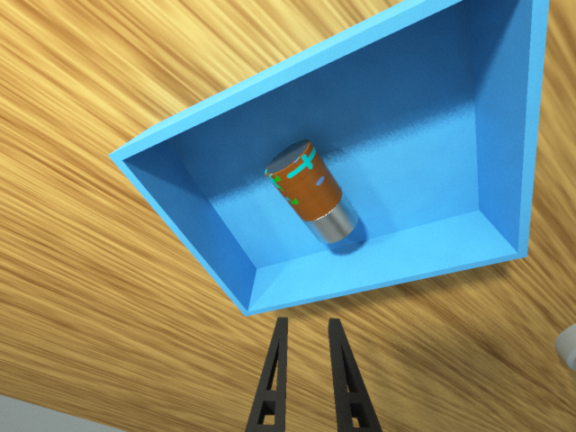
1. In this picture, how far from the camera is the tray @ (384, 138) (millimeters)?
The tray @ (384, 138) is at a depth of 166 mm.
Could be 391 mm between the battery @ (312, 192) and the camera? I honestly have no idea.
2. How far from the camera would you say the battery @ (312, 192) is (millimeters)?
The distance from the camera to the battery @ (312, 192) is 155 mm.
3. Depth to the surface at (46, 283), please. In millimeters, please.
The surface at (46, 283) sits 281 mm from the camera.
